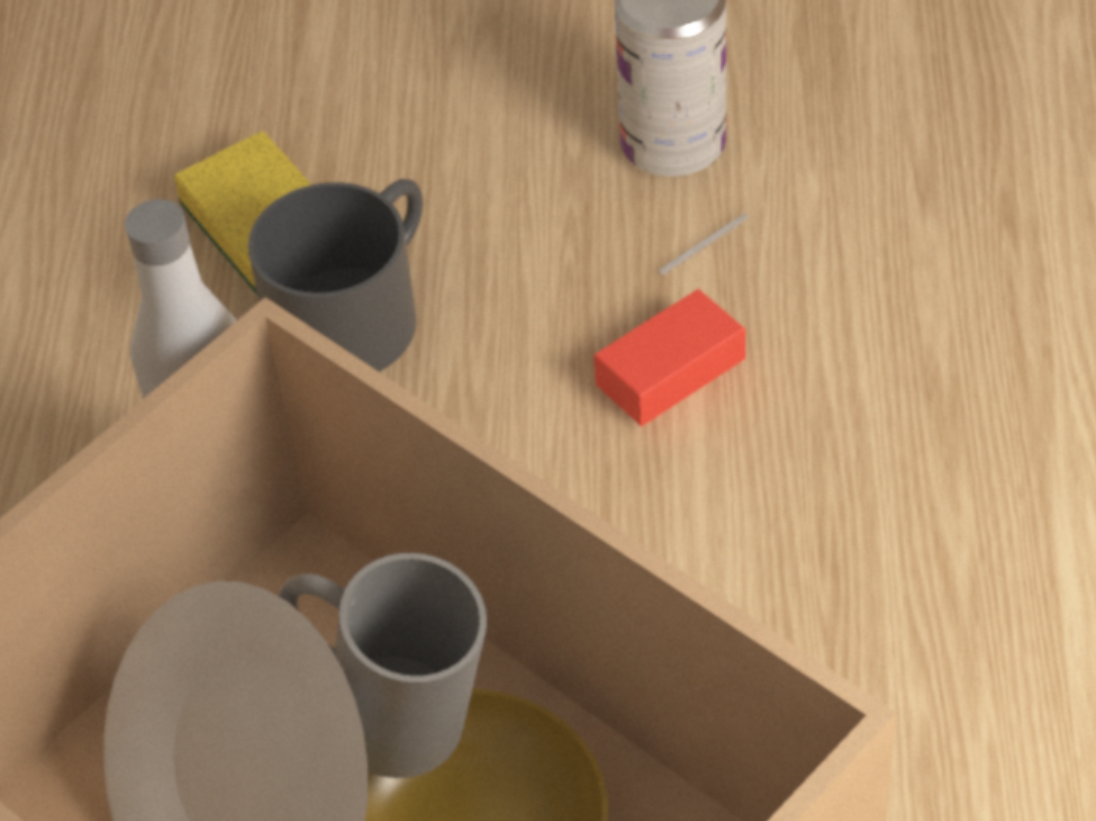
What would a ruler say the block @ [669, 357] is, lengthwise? 0.3 feet
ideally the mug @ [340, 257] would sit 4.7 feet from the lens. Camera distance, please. 5 feet
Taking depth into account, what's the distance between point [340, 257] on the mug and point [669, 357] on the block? 0.7 feet
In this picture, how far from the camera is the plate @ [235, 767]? 4.2 feet
